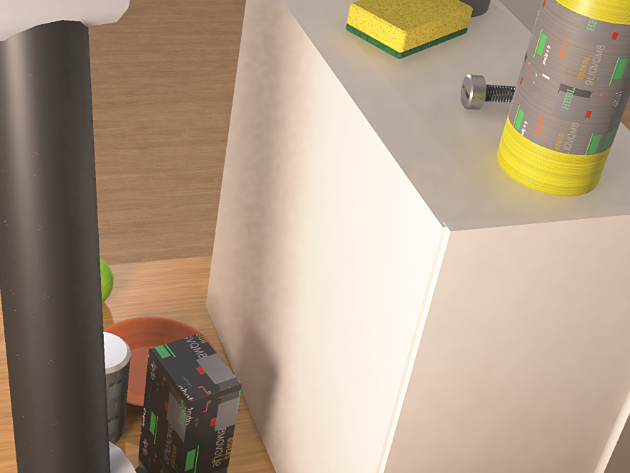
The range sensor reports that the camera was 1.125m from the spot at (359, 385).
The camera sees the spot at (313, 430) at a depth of 1.254m.
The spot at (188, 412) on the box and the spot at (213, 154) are 2.246m apart.
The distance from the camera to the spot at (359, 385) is 1.125m.
